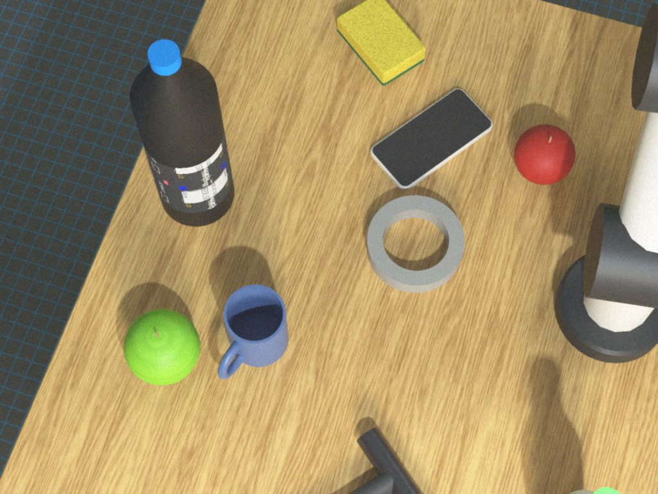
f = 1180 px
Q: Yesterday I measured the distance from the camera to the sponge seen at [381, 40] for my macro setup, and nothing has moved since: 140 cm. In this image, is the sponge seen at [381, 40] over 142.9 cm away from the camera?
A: No
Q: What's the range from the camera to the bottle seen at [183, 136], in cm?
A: The depth is 113.9 cm.
